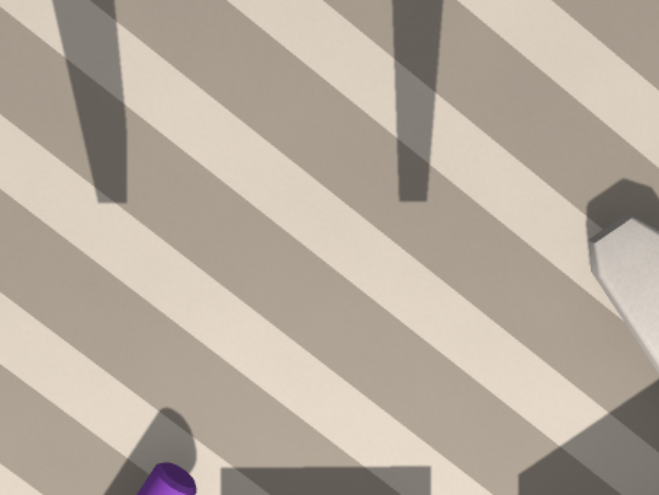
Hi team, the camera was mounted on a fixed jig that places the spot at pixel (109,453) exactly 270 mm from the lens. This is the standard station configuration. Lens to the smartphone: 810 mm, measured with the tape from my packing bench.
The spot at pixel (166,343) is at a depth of 266 mm.
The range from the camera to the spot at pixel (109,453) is 270 mm.
